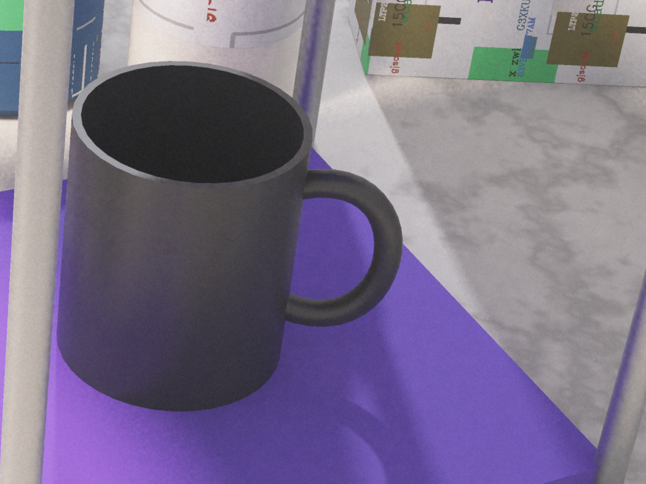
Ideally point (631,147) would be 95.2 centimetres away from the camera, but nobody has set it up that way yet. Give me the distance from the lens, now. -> approximately 91 centimetres
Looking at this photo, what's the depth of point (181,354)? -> approximately 68.7 centimetres
